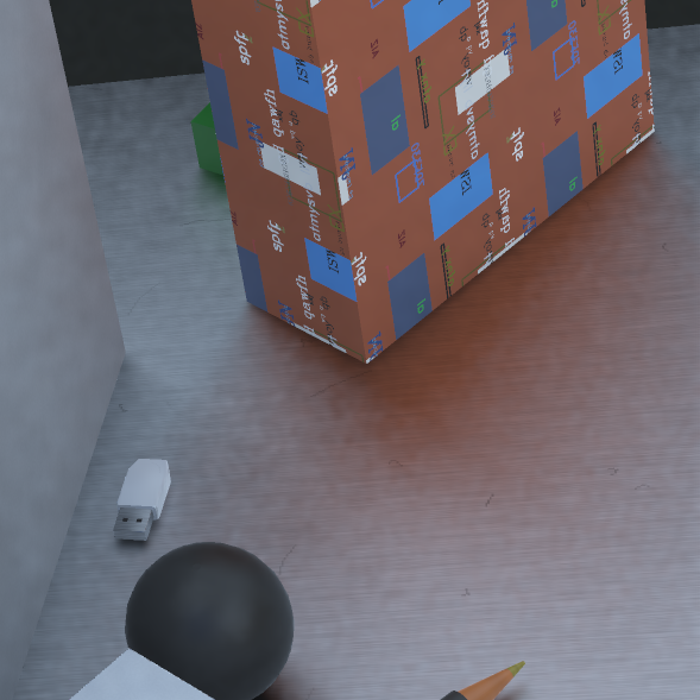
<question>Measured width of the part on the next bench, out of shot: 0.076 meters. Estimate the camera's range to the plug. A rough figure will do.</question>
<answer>1.21 meters.</answer>
